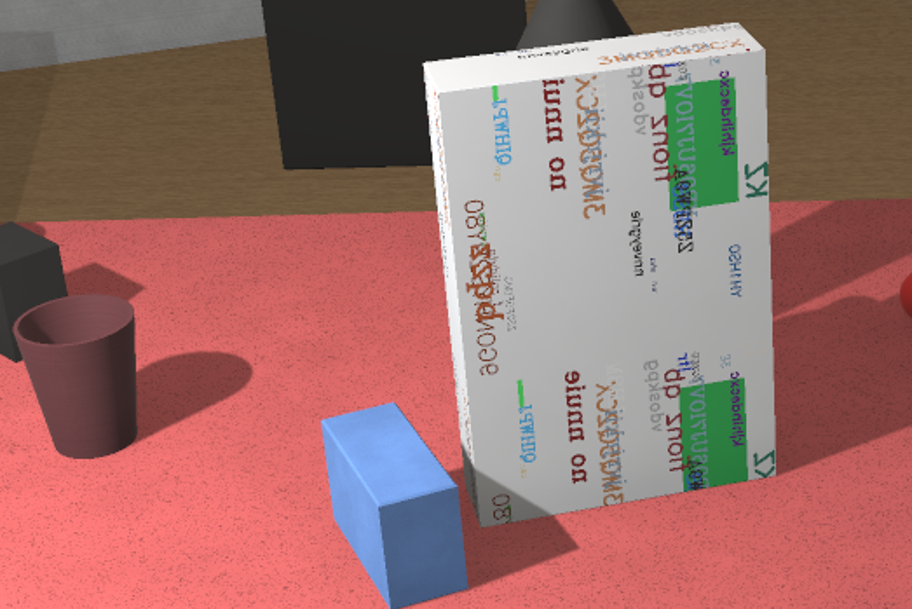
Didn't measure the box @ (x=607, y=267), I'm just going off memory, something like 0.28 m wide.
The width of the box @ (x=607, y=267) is 0.2 m.
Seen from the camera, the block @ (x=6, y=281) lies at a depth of 1.52 m.
